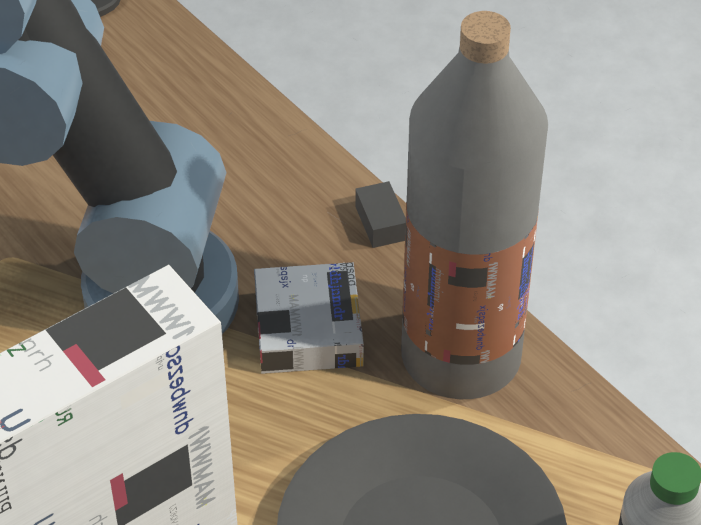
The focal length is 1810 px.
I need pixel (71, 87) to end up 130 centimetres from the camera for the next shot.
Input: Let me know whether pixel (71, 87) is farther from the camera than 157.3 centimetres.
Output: No
